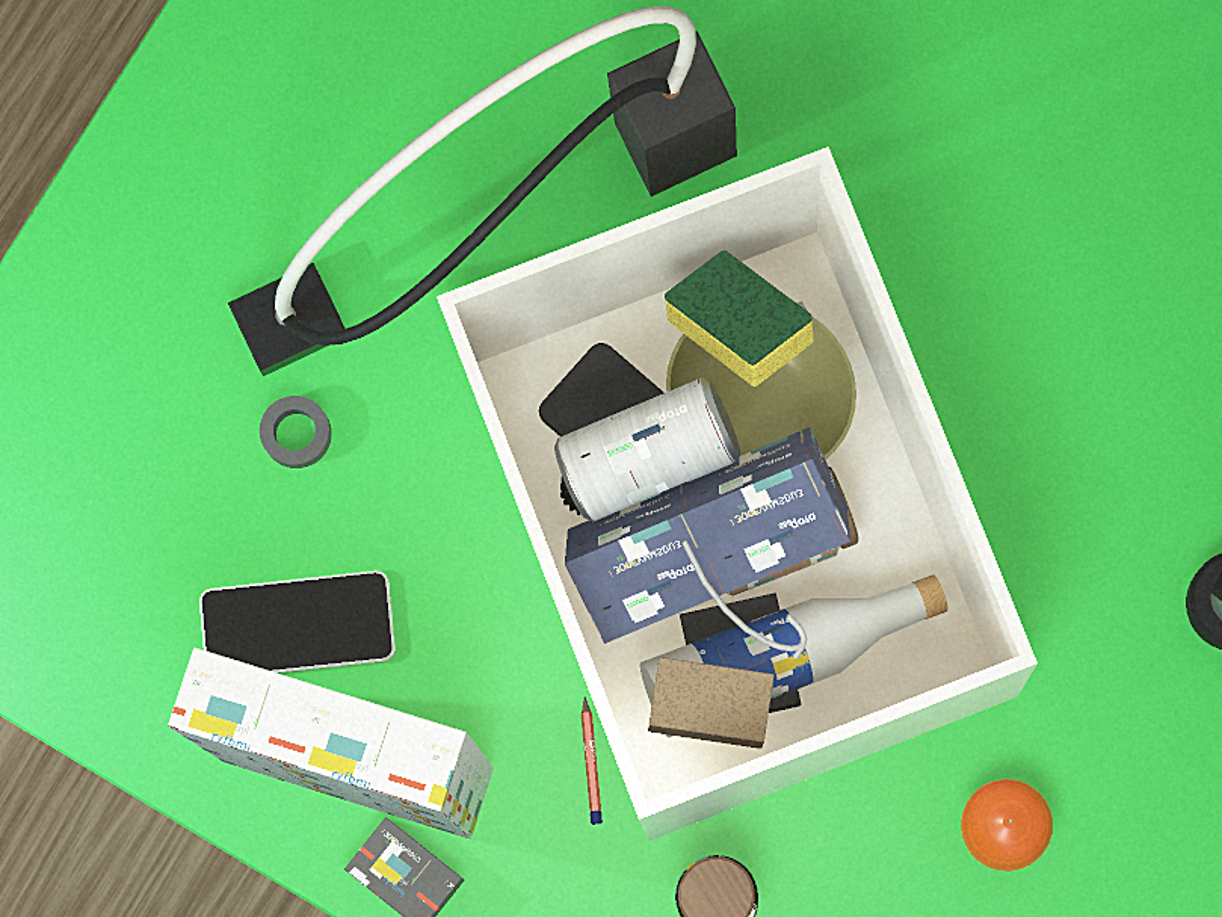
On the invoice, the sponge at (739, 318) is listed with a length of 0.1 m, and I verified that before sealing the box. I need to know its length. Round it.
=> 0.1 m
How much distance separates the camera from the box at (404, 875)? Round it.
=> 2.9 m
